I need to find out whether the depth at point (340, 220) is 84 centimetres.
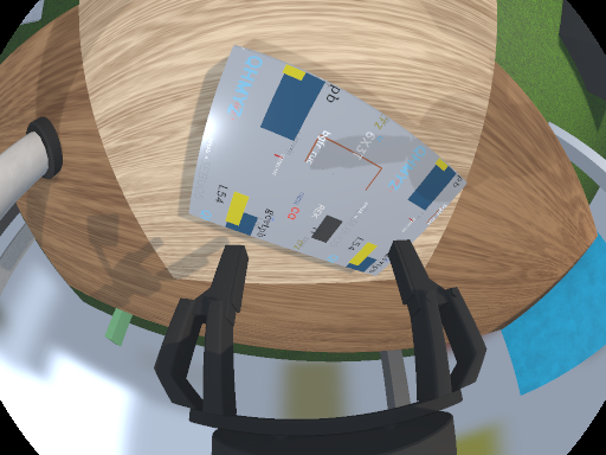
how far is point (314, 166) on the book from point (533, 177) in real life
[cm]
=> 29.9
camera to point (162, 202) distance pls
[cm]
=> 20.2
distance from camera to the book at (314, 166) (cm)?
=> 16
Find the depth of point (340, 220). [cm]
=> 19.5
